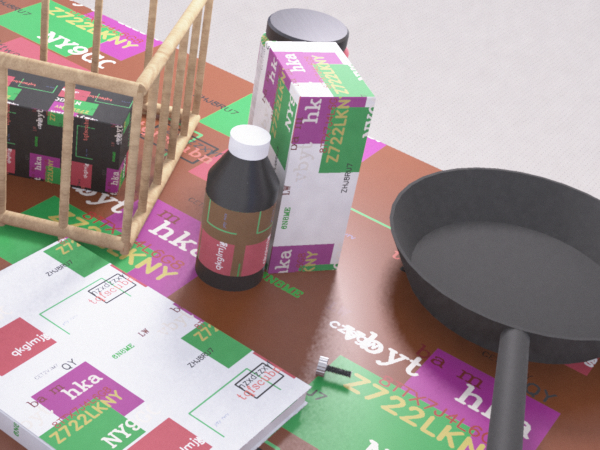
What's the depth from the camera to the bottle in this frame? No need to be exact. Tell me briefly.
The bottle is at a depth of 79 cm.
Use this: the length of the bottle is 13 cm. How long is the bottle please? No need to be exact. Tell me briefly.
The longest visible dimension of the bottle is 13 cm.
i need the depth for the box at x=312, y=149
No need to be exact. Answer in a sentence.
The camera is separated from the box at x=312, y=149 by 79 cm.
